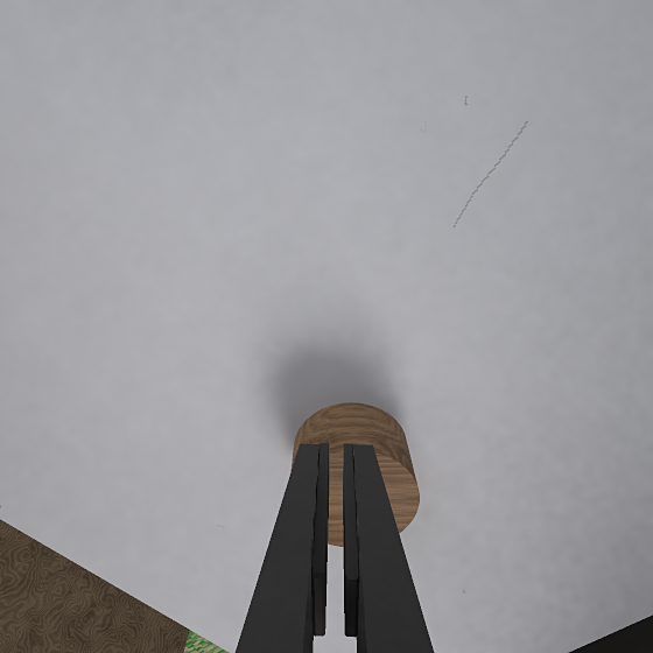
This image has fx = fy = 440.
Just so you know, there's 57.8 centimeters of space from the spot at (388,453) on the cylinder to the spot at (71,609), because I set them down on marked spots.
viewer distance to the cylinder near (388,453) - 18 centimeters.
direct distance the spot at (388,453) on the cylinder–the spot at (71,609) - 57.8 centimeters.
